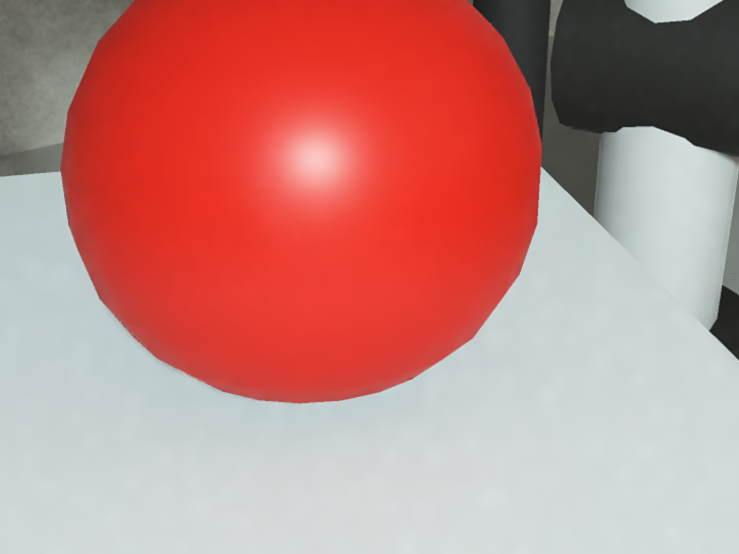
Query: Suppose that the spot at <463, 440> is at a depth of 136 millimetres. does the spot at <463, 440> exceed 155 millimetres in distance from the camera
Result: no
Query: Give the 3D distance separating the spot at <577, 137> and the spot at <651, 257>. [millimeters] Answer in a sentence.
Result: Going straight from the spot at <577, 137> to the spot at <651, 257> covers 357 millimetres.
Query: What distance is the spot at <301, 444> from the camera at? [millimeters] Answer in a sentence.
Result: The spot at <301, 444> is at a depth of 136 millimetres.
